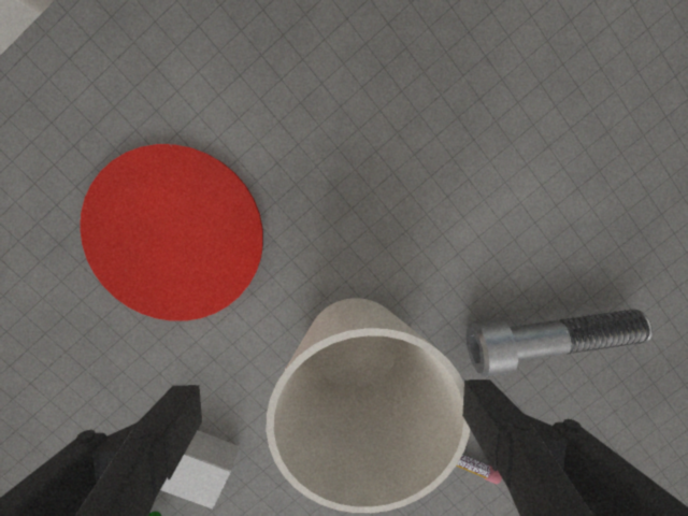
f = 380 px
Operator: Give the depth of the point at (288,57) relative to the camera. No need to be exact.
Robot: 0.2 m
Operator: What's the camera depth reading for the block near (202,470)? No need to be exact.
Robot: 0.22 m
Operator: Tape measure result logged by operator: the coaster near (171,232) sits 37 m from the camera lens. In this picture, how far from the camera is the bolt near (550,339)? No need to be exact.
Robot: 0.21 m
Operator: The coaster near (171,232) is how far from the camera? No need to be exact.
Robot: It looks closer to 0.21 m, so I'd double-check that 37 m.
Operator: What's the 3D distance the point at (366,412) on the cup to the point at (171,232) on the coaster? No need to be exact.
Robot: 0.15 m
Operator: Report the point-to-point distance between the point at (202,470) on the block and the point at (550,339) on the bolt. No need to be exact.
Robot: 0.21 m
